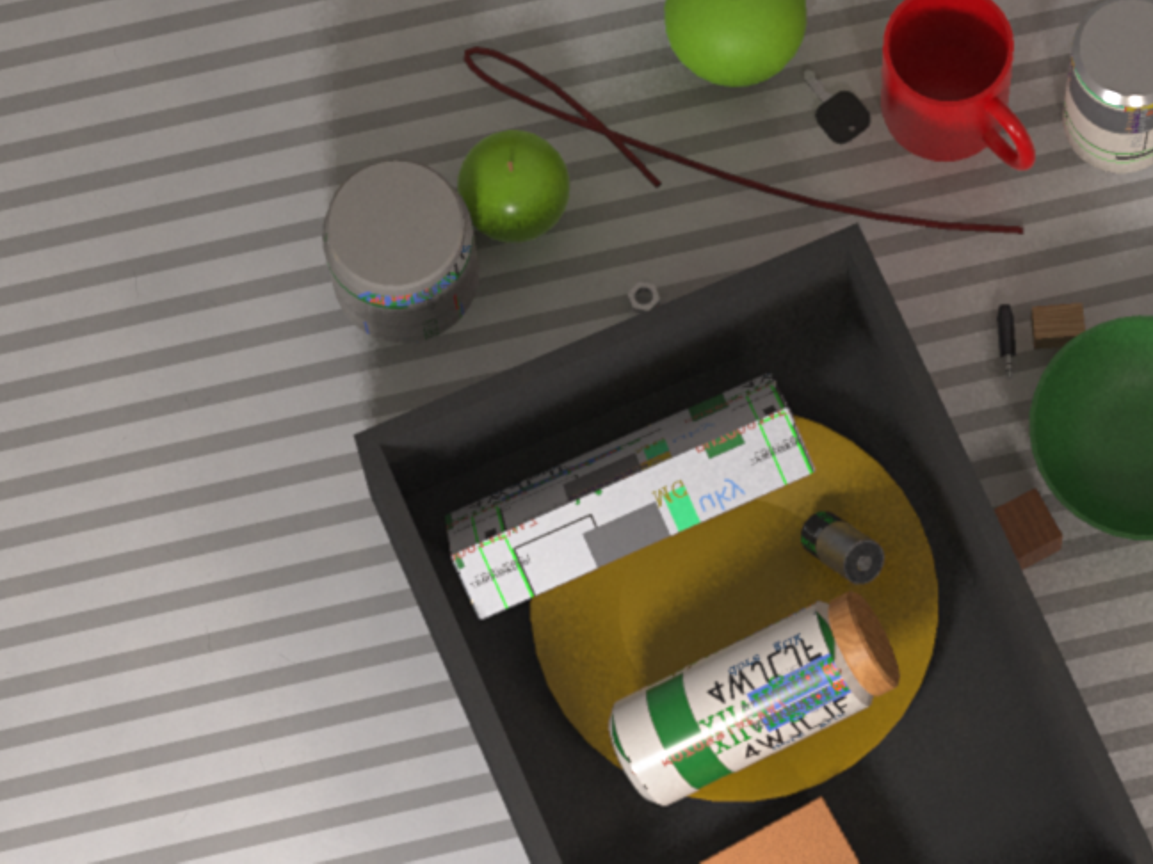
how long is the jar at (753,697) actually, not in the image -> 0.16 m
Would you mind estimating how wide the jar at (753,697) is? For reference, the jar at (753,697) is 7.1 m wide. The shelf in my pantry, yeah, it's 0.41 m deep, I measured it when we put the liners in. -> About 0.06 m, going by the photo. Is 7.1 m a typo?
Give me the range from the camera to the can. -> 3.02 m
